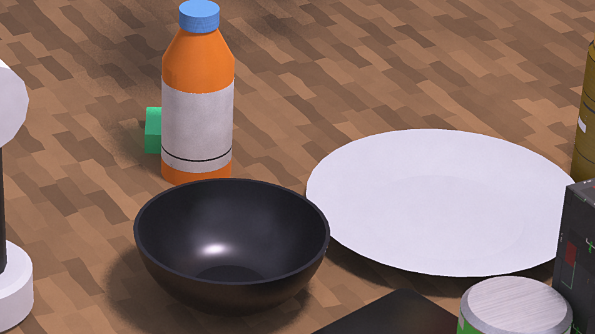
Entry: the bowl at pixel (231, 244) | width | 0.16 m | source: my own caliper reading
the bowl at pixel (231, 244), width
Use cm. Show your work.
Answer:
Actual span ≈ 16.0 cm (as stated)
There's nothing to calculate: the width is 16.0 cm.
